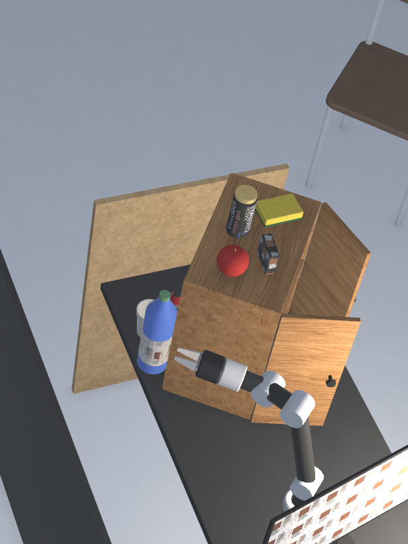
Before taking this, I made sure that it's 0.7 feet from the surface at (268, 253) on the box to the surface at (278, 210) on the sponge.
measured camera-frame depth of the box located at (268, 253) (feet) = 12.7
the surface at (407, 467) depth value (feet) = 12.3
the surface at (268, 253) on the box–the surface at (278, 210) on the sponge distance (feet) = 0.7
